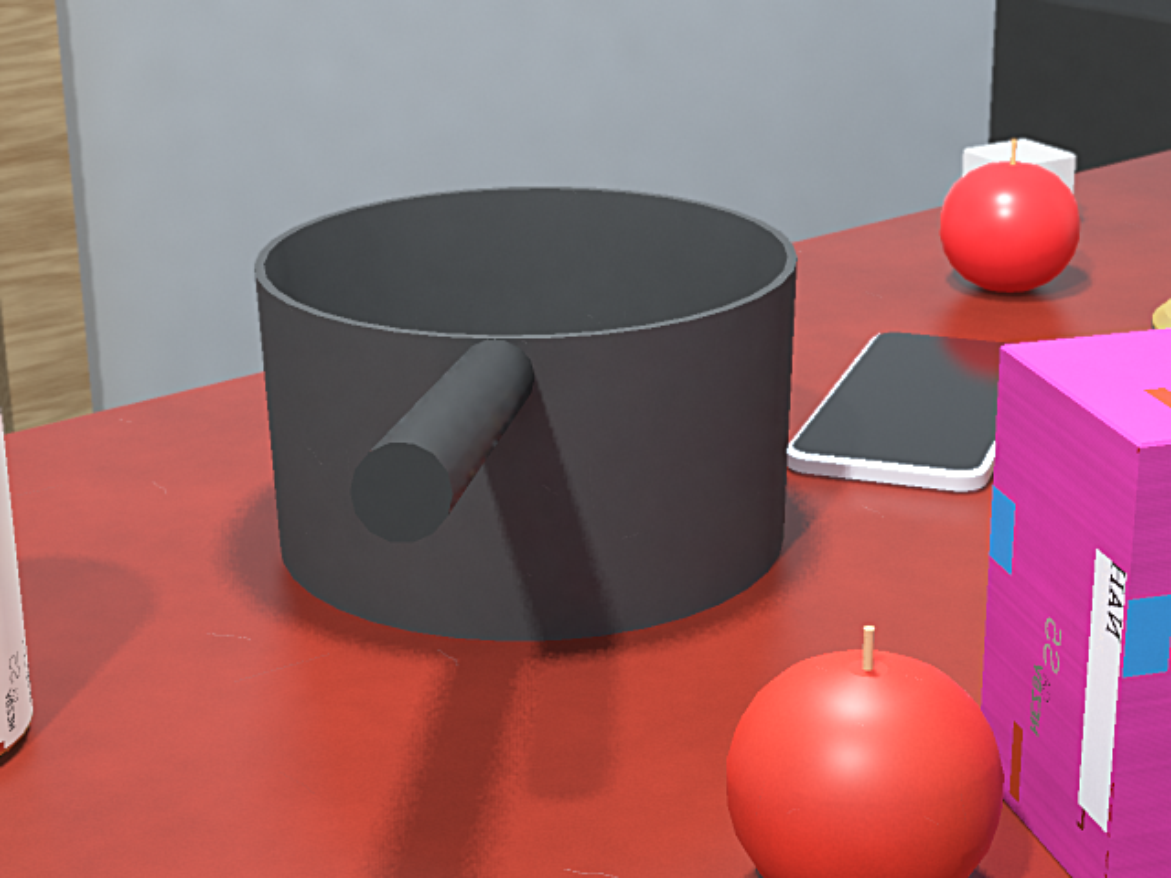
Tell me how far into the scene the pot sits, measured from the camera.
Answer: 26.3in.
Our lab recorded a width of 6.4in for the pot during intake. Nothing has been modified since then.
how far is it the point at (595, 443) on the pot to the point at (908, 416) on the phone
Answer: 8.3in.
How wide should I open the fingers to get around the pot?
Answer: 6.4in.
